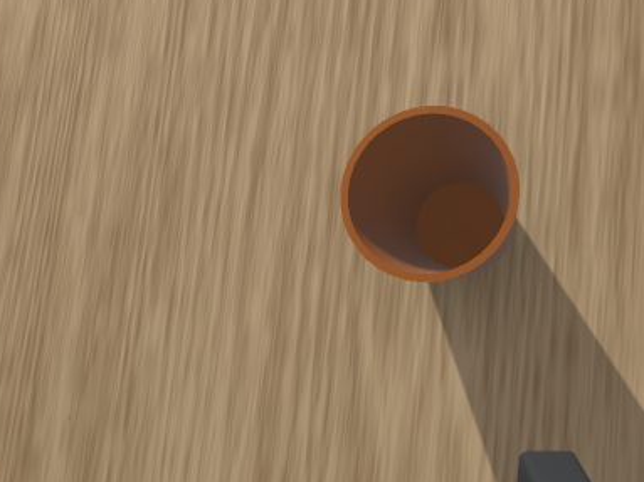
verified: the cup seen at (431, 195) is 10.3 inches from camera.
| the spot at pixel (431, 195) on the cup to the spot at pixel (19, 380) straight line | 7.6 inches |
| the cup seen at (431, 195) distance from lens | 10.3 inches |
